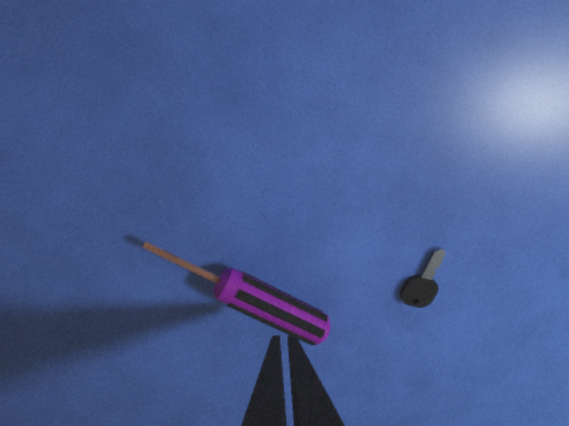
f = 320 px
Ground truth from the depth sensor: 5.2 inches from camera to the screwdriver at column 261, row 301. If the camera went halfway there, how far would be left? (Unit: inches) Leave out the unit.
2.6

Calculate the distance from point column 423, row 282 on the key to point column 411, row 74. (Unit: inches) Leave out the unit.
3.5

